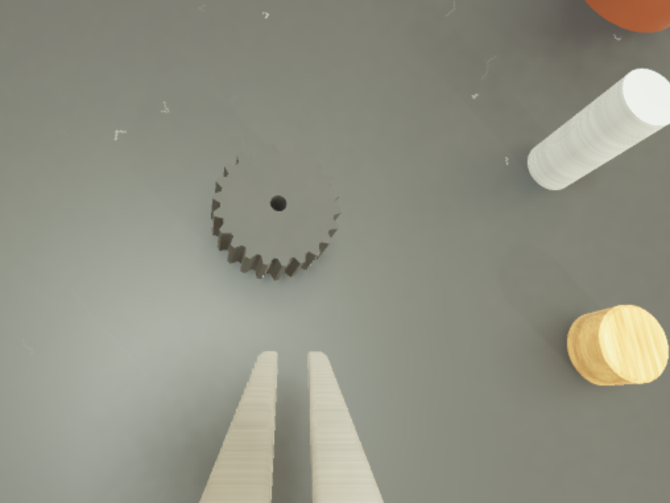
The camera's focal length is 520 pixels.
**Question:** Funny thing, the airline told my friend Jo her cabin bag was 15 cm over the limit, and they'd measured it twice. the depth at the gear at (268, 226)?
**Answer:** Approx. 18.9 cm.

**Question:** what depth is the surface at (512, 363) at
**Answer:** Approx. 22.1 cm.

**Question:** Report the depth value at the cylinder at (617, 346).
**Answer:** Approx. 21.1 cm.

